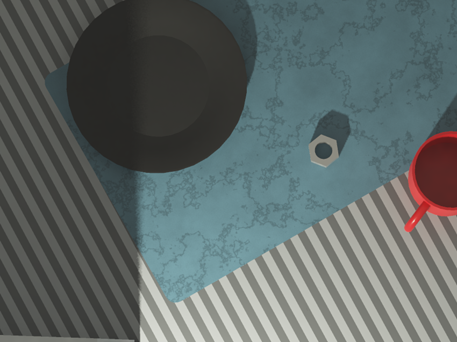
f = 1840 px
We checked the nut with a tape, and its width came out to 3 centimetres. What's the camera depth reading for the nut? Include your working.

Physical span ≈ 3.0 cm (given)
Endpoints: (309, 153), (337, 148)
Apparent span = √((337 − 309)² + (153 − 148)²) = 28 px
Depth = focal length × physical span ÷ apparent span = 1840 × 3.0 ÷ 28 = 197.1 cm
